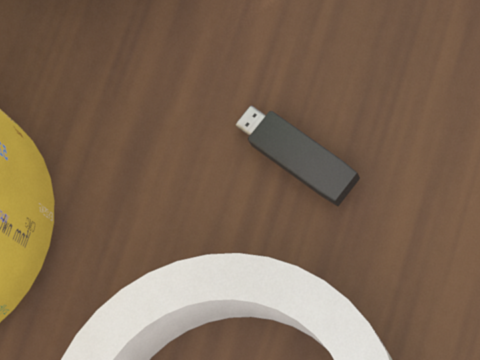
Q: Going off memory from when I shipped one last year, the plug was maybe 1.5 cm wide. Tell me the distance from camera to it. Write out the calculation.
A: True span ≈ 1.3 cm
Opposite edges: (284, 169), (308, 136)
Span in pixels = √((308 - 284)² + (169 - 136)²) = 41 px
Focal length ≈ 1360 px
Depth = focal length × true span / span in pixels = 1360 × 1.3 / 41 = 43.1 cm
